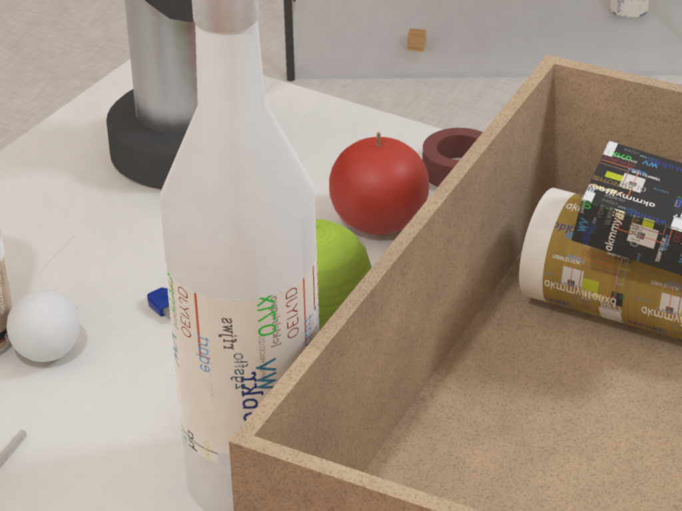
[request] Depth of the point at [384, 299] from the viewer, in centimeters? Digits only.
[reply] 93.4
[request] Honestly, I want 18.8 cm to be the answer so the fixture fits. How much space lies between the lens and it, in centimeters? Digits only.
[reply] 93.4
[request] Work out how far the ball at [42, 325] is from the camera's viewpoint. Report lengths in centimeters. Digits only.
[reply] 103.3
